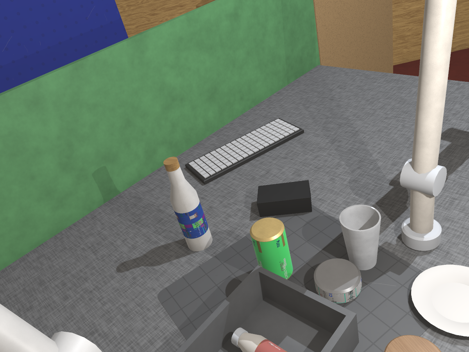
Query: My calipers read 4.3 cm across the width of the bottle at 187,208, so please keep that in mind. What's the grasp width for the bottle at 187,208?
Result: 4.3 cm
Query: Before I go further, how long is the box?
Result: 9.4 cm
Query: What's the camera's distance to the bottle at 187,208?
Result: 65.8 cm
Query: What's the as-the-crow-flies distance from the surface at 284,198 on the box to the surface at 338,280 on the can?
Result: 19.7 cm
